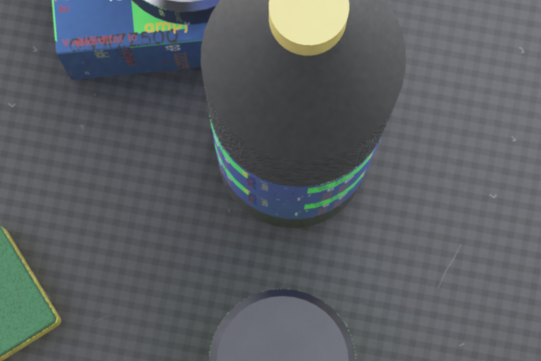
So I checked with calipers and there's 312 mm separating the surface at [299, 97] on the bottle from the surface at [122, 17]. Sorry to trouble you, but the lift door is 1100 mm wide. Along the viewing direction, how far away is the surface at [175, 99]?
about 1093 mm
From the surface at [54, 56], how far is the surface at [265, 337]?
about 309 mm
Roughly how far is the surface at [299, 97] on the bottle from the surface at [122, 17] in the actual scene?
312 mm
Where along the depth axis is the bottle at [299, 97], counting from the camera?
about 740 mm
